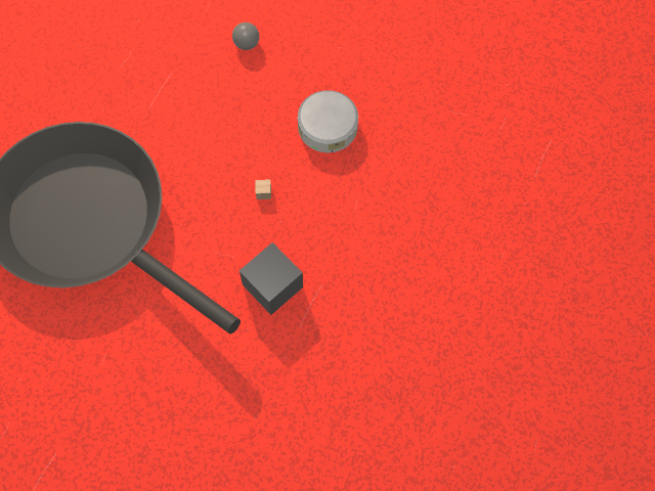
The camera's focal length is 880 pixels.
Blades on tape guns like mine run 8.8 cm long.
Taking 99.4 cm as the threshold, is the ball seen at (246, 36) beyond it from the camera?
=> Yes.
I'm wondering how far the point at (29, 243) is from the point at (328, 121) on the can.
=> 43.8 cm.
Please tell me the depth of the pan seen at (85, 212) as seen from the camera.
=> 119.8 cm.
